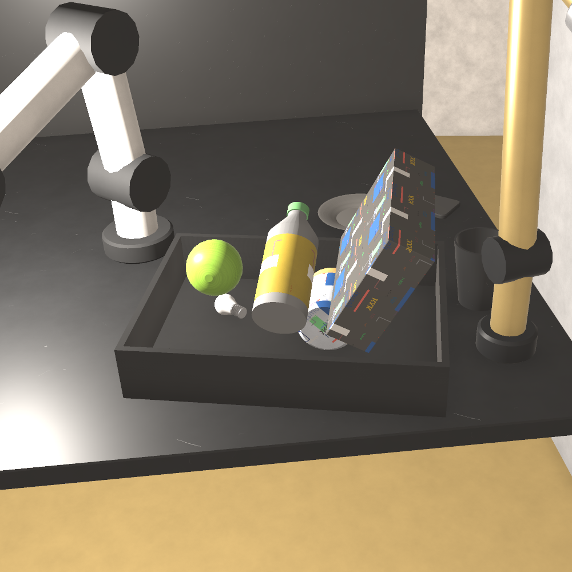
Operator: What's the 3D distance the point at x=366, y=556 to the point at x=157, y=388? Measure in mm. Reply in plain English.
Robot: I get 876 mm.
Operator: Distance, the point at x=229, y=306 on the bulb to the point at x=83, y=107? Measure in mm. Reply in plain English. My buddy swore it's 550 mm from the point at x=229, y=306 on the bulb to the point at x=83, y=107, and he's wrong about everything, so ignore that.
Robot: Close to 850 mm.
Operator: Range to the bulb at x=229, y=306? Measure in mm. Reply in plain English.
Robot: About 1155 mm from the camera.
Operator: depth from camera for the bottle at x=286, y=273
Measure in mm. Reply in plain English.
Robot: Close to 1026 mm.
